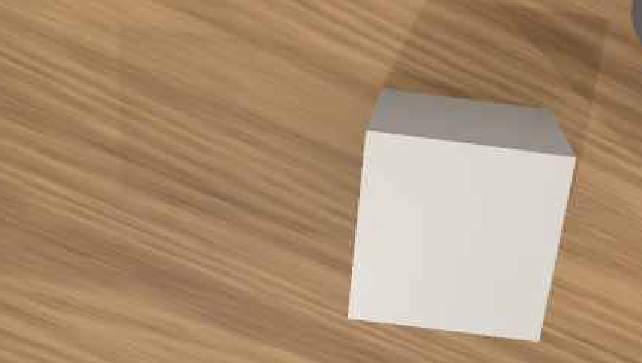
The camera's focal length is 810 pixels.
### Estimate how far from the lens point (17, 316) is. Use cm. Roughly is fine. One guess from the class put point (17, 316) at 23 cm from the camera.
approx. 29 cm

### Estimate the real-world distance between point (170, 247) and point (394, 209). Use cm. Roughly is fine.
approx. 10 cm

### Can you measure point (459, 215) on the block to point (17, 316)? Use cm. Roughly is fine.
approx. 17 cm

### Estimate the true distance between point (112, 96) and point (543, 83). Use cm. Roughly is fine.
approx. 13 cm

